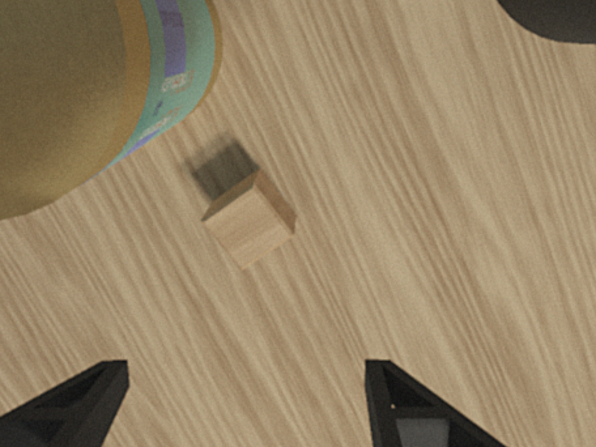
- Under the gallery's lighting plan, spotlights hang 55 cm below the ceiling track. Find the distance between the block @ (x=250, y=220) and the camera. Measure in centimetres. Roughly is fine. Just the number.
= 17
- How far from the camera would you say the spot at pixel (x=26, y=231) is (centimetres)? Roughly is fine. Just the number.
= 20
